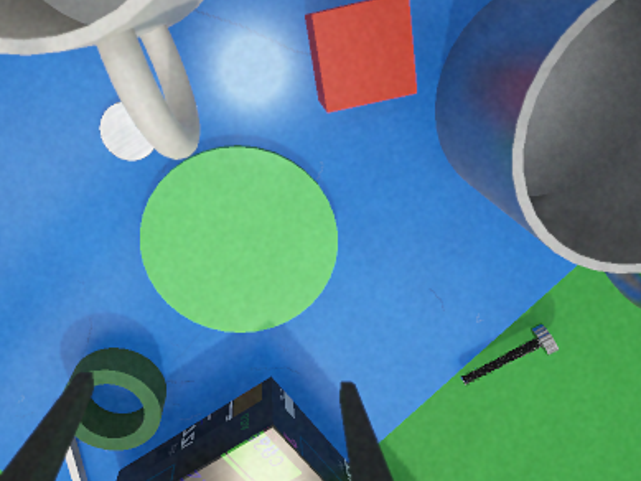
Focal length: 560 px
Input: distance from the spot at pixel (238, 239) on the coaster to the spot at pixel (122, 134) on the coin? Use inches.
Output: about 2.5 in
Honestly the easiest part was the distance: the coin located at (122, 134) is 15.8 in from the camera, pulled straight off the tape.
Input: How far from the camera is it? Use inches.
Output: 15.8 in
